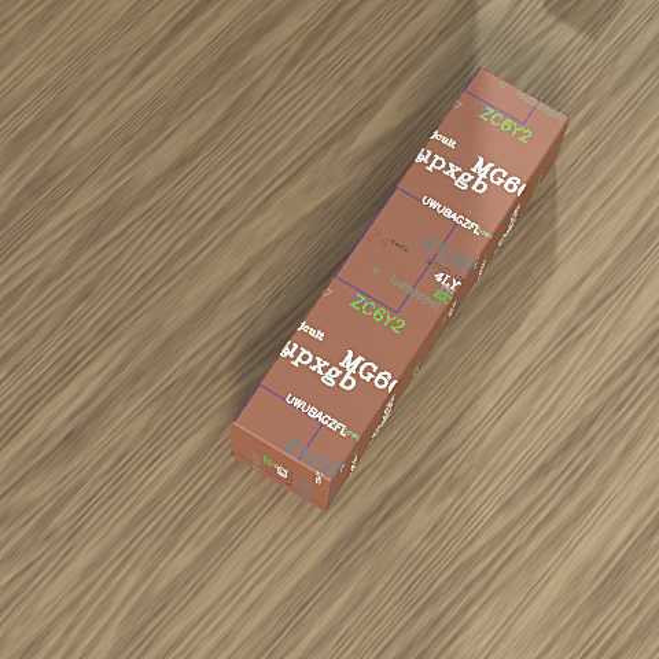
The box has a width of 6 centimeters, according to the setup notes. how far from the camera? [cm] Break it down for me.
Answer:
Actual size ≈ 6.0 cm, as given
Edges: (350, 254), (450, 319)
Size in pixels = √((450 - 350)² + (319 - 254)²) = 119 px
Focal length ≈ 1870 px
Depth = focal length · actual size / size in pixels = 1870 · 6.0 / 119 = 94.3 cm
